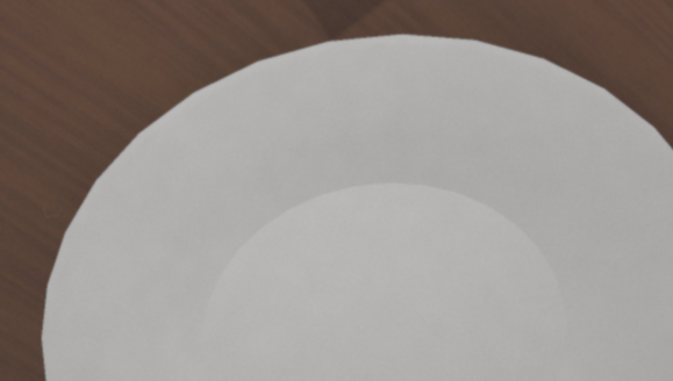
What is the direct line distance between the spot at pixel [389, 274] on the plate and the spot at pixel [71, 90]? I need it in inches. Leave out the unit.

4.7

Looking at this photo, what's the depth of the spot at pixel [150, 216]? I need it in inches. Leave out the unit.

7.4

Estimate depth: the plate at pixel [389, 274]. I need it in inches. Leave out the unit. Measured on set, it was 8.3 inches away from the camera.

8.3

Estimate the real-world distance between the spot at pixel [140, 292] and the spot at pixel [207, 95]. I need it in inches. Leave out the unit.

2.9

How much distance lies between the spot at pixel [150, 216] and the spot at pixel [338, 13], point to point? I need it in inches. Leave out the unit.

3.3

